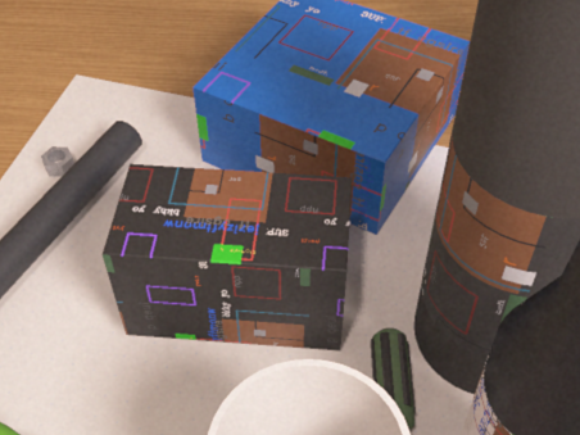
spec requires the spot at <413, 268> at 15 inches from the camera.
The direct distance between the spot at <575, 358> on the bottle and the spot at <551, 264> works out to 3 inches.
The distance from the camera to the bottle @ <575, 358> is 11 inches.
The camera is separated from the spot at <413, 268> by 20 inches.
